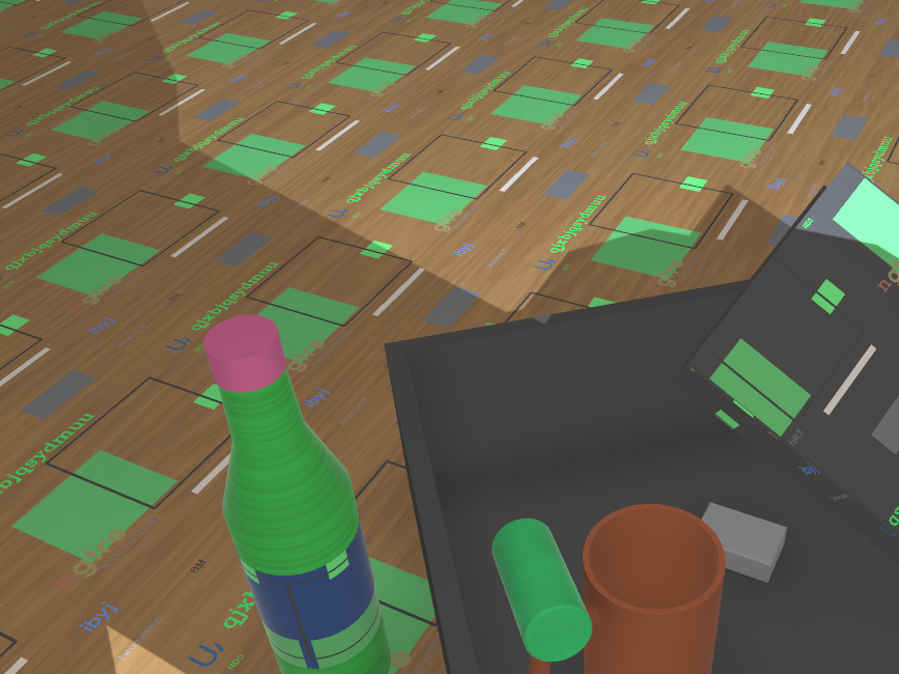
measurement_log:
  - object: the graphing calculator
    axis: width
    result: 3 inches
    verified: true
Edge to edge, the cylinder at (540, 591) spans 1.2 inches.
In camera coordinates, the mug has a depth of 18.3 inches.
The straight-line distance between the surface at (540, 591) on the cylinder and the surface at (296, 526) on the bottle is 4.4 inches.
